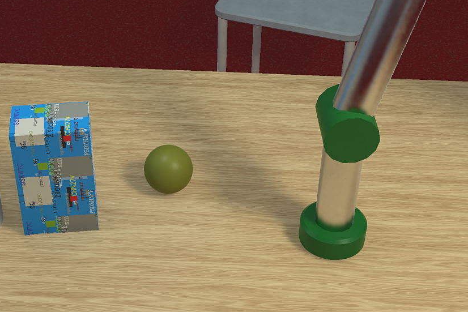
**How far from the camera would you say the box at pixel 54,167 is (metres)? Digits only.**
1.092

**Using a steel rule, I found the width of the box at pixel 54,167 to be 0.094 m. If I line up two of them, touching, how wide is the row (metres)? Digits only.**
0.188

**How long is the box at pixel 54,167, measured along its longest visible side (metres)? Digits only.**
0.168

